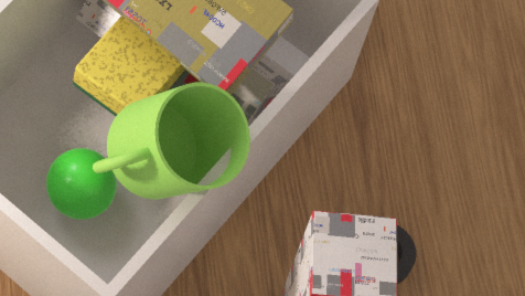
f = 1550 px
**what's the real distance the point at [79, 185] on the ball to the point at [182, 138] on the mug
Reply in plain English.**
Straight-line distance, the point at [79, 185] on the ball to the point at [182, 138] on the mug: 0.11 m.

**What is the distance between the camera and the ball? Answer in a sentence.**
The range from the camera to the ball is 1.43 m.

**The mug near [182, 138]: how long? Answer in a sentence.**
The span of the mug near [182, 138] along its longest direction is 0.13 m.

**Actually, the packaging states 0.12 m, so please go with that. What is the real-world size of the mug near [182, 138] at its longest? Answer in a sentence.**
The overall length of the mug near [182, 138] works out to 0.12 m.

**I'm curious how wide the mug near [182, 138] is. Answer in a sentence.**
The mug near [182, 138] has a width of 0.08 m.

